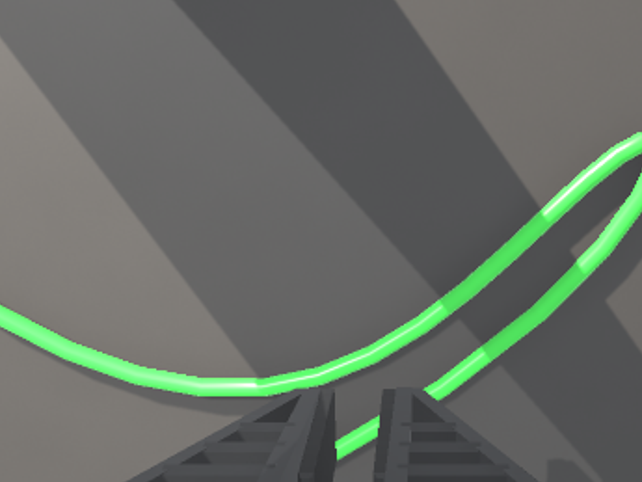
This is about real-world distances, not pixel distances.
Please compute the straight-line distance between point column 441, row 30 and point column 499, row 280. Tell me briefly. 5.8 centimetres or so.
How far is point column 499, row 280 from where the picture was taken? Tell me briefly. Maybe 19.1 centimetres.
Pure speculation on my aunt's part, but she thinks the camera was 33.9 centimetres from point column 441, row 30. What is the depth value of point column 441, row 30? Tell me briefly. About 17.8 centimetres.
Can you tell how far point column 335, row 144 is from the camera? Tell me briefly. About 18.8 centimetres.
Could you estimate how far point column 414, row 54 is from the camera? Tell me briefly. About 18 centimetres.
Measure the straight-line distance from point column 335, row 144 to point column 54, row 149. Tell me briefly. Roughly 6.3 centimetres.
